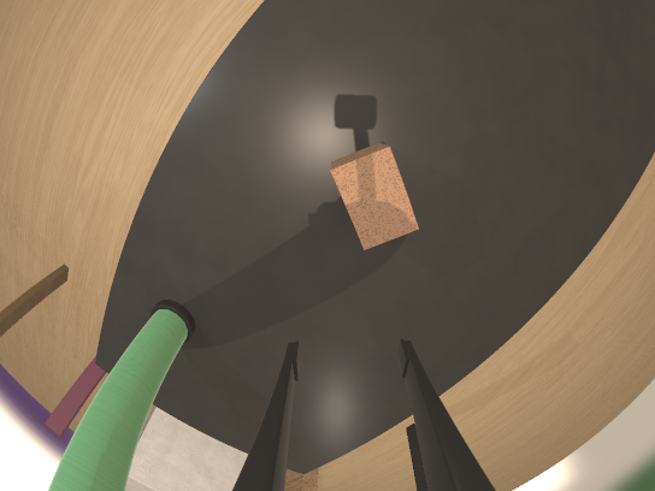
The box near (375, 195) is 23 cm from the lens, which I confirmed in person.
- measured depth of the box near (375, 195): 23 cm
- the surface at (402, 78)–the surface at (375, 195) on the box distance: 12.5 cm
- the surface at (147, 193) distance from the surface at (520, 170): 42.2 cm
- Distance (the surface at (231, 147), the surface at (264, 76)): 7.8 cm
